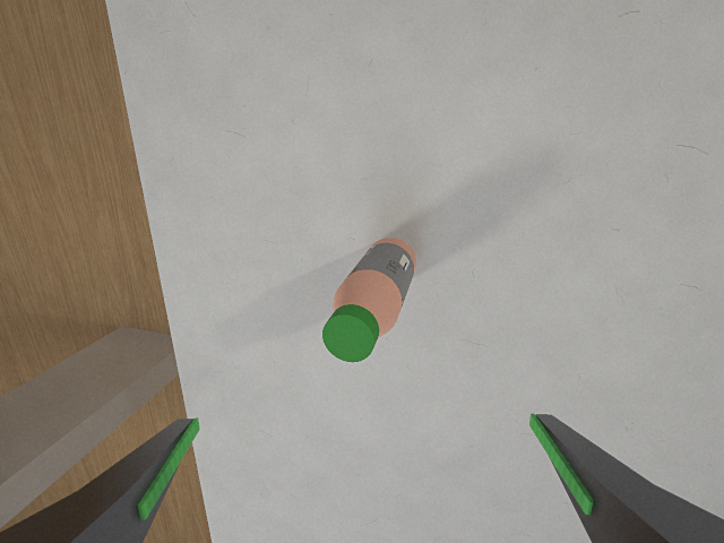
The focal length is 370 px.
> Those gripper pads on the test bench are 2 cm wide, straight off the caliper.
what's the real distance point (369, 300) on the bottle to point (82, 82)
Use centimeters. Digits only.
153.7
